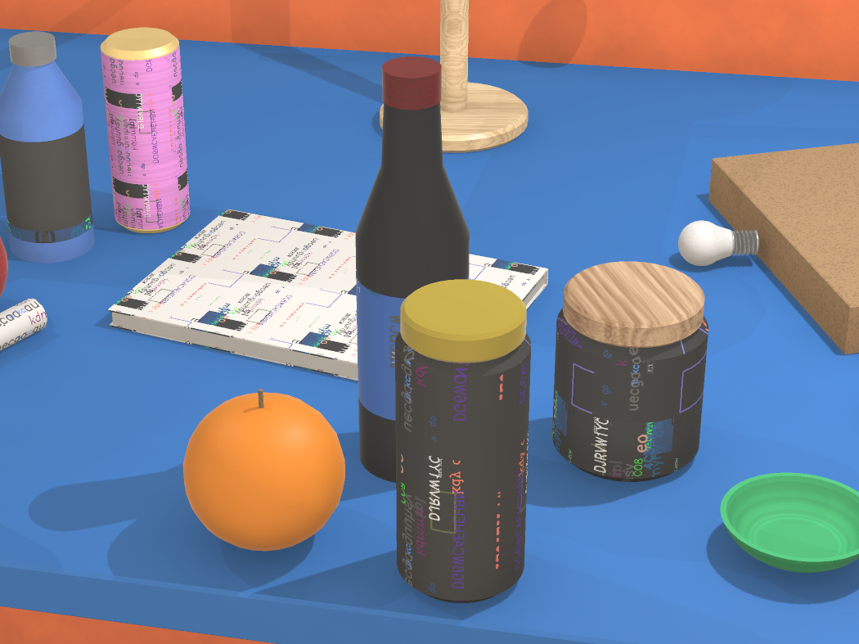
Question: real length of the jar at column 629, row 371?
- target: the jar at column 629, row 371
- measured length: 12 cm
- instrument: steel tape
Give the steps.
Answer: True span ≈ 12.0 cm (given)
Answer: 12.0 cm
